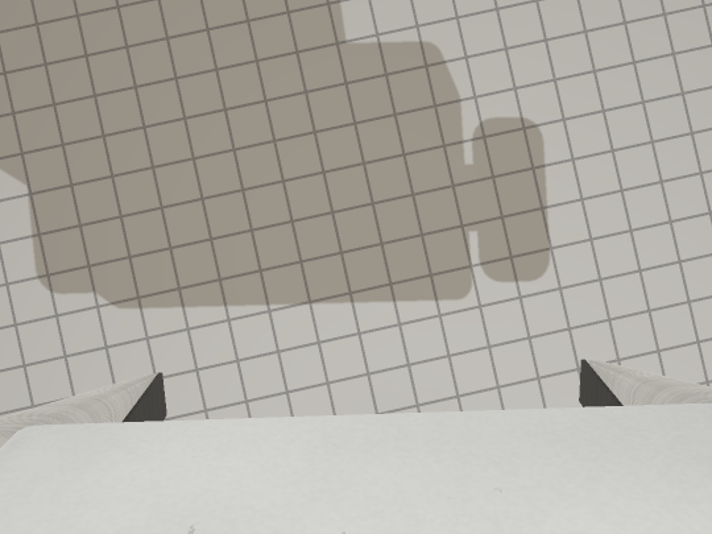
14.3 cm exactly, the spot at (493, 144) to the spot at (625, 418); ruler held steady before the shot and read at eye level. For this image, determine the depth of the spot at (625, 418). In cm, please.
8.3 cm.
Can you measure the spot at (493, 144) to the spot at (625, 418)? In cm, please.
It comes to 14.3 cm.
